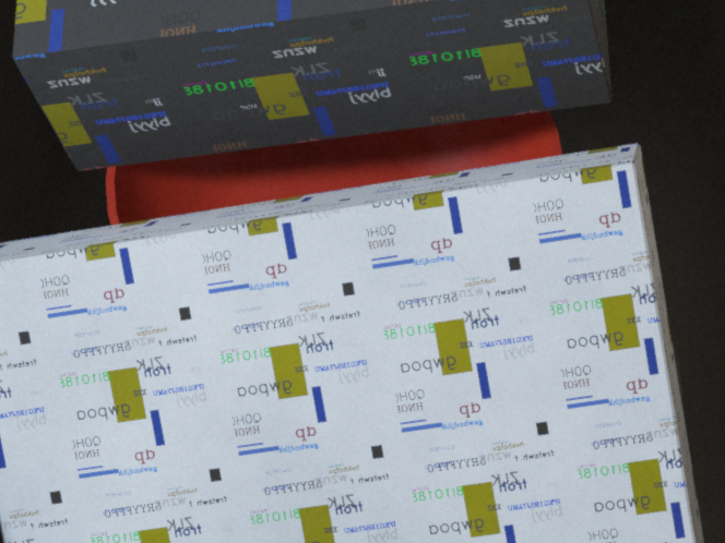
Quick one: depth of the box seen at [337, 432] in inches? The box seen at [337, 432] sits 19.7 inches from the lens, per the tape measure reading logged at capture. 19.7 inches
